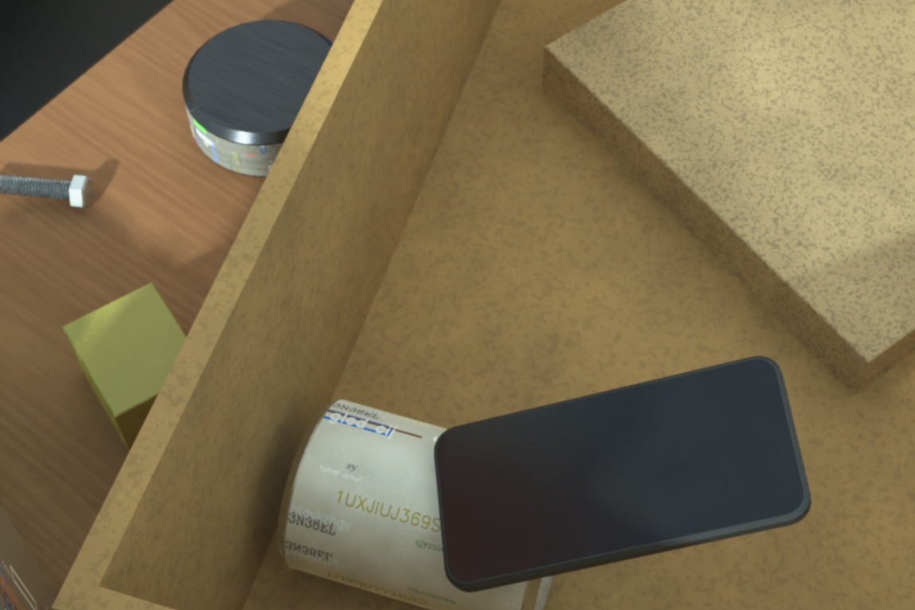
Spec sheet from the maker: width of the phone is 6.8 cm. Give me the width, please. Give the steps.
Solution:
True size ≈ 6.8 cm, as given
No estimate is needed, so the answer is 6.8 cm.
